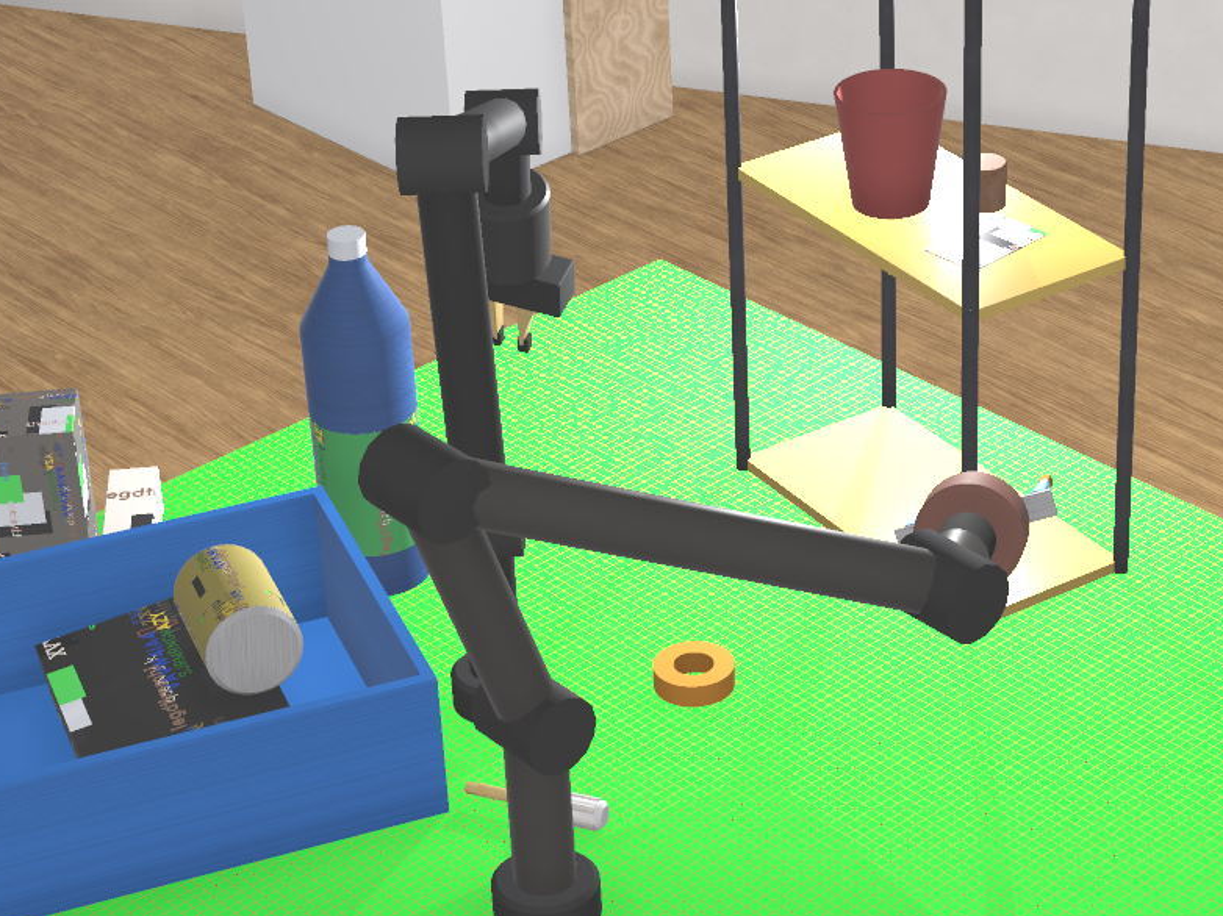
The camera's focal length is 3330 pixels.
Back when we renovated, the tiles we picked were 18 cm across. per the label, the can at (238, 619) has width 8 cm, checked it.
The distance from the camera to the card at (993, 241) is 287 cm.
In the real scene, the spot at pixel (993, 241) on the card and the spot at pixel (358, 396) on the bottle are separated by 57 cm, point to point.
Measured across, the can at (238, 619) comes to 8 cm.
